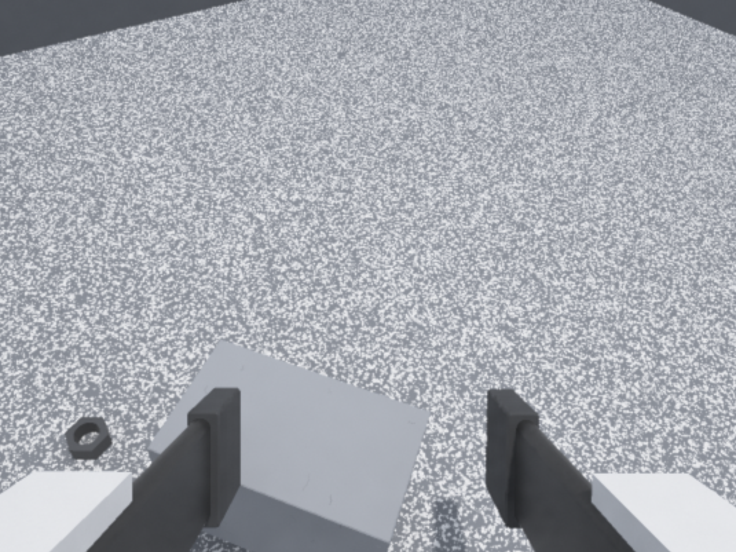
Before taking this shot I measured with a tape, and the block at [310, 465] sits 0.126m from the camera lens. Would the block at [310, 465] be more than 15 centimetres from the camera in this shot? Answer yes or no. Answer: No.
